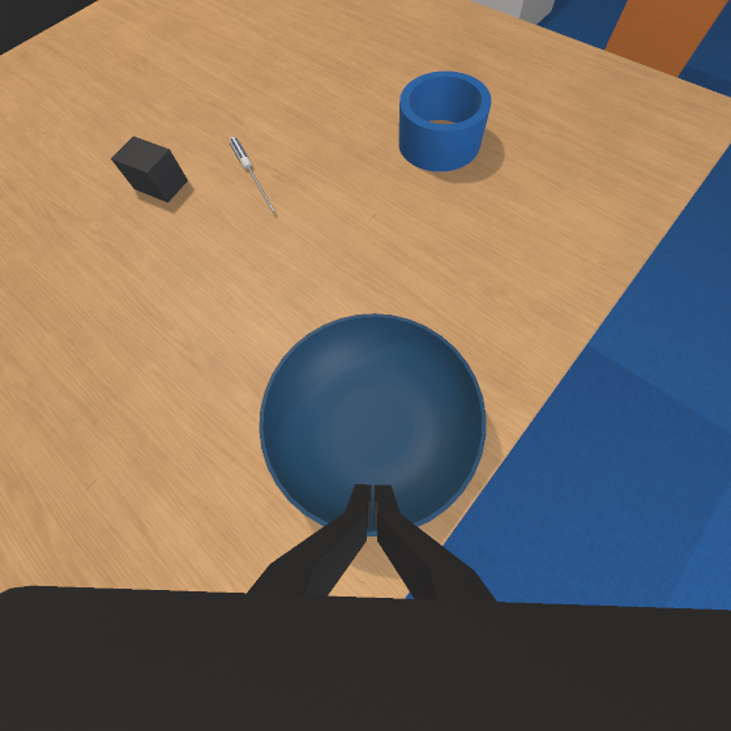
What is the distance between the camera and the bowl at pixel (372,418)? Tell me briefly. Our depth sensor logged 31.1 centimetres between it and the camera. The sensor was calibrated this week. 31.1 centimetres, as you mentioned.
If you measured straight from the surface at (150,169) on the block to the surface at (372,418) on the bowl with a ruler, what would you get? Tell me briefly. 34.7 centimetres
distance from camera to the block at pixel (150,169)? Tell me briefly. 38.6 centimetres from the camera.
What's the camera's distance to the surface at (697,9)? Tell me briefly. 122.1 centimetres from the camera.
